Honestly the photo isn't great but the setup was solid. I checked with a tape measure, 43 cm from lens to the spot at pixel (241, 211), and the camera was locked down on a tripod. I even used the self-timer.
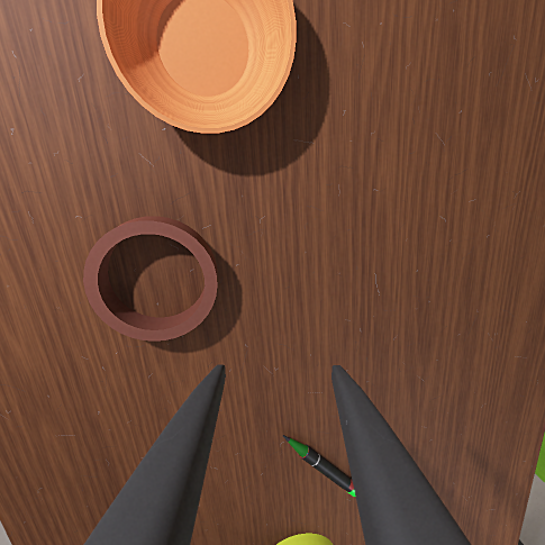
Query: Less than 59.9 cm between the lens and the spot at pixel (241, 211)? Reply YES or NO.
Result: YES
